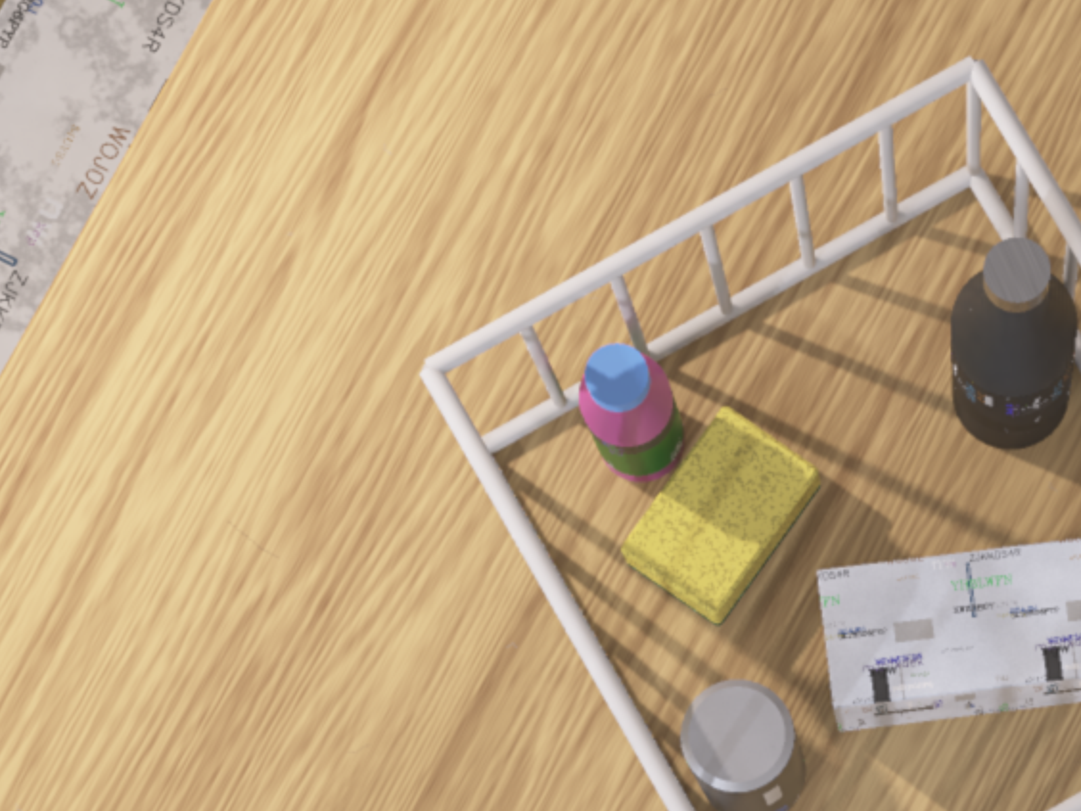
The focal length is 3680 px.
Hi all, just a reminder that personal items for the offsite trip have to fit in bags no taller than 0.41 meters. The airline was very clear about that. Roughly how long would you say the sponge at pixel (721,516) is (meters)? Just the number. 0.09
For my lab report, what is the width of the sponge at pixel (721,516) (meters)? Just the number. 0.06
